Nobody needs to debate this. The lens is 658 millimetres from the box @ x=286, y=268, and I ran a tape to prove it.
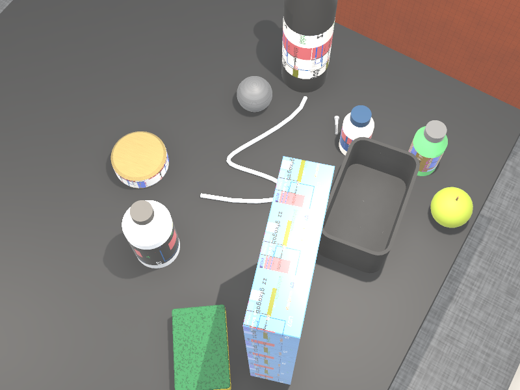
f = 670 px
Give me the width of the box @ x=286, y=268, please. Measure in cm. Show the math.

Depth ≈ 65.8 cm (from the question)
Opposite edges: (257, 264), (312, 275)
Apparent size = √((312 − 257)² + (275 − 264)²) = 56 px
Actual size = depth × apparent size ÷ focal length = 65.8 × 56 ÷ 670 = 5.5 cm
